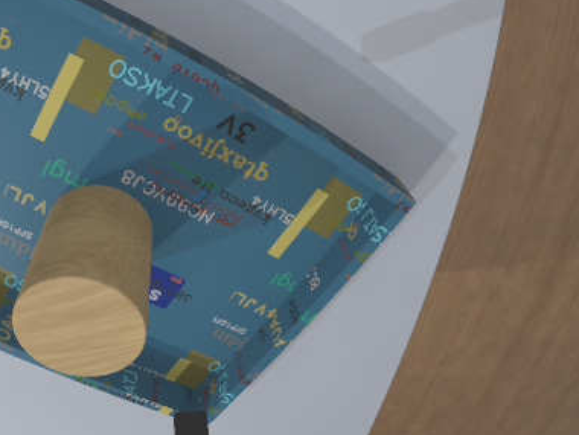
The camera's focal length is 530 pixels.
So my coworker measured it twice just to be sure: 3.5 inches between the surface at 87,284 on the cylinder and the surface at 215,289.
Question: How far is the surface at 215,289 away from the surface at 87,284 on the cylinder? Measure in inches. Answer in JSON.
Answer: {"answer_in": 3.5}

